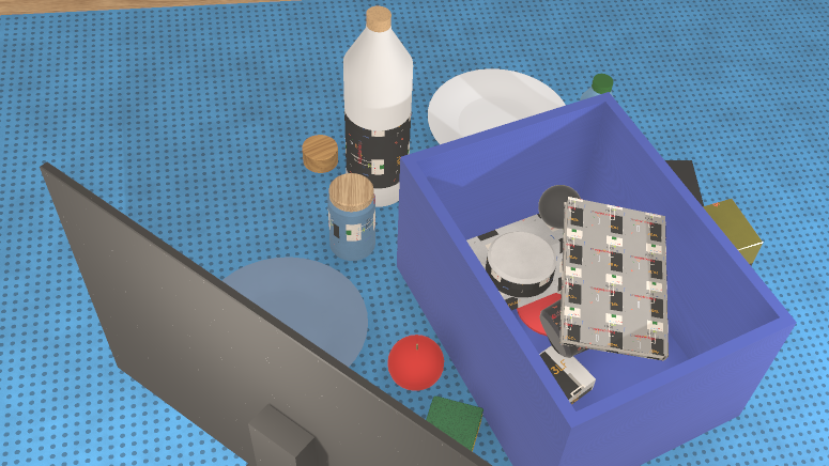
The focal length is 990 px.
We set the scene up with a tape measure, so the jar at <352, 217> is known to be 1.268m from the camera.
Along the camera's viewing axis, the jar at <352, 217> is 1.268m out.
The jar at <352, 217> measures 0.059m across.
